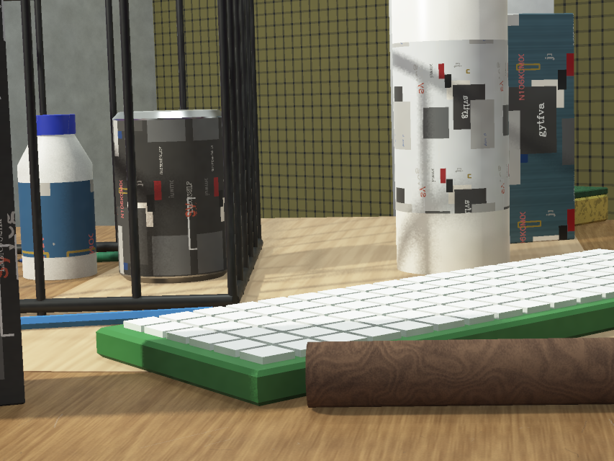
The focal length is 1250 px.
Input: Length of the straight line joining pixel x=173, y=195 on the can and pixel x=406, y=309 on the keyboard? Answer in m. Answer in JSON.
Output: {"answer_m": 0.251}
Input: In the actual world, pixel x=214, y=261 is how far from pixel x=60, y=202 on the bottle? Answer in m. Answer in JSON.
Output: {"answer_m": 0.112}
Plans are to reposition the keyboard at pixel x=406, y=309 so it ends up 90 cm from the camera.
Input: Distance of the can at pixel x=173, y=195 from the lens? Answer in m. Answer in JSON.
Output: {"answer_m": 0.794}
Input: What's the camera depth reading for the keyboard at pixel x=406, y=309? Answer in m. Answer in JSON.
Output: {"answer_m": 0.588}
